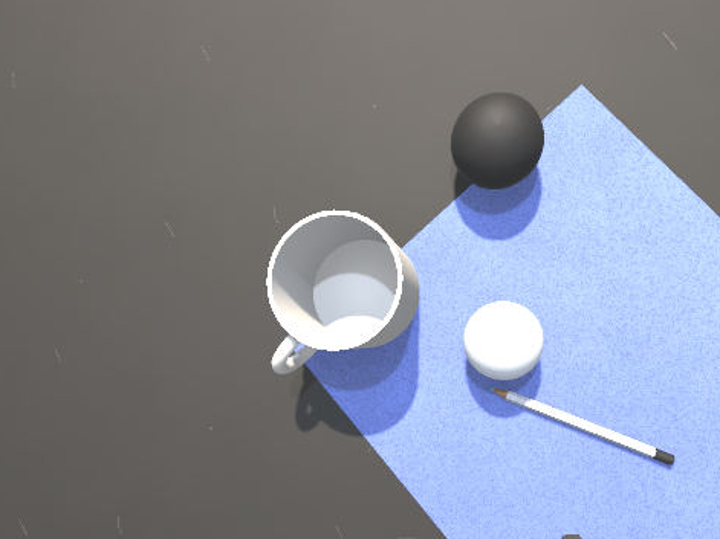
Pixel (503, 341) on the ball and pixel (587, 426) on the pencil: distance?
approx. 10.2 cm

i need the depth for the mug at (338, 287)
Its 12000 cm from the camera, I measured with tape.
About 40.5 cm, going by the photo. Is 12000 cm a typo?

